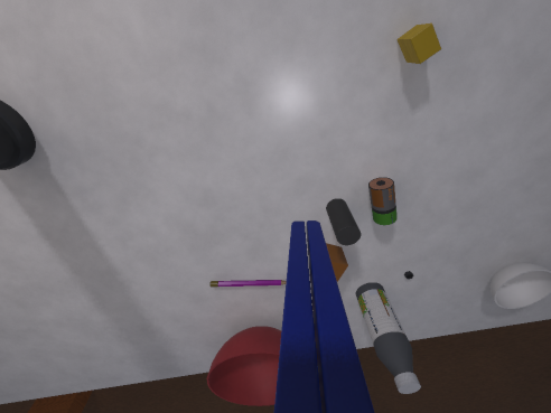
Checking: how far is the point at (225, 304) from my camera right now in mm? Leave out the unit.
507

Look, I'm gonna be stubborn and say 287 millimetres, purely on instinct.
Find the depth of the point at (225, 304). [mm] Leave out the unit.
507

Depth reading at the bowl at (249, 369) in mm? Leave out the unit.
585

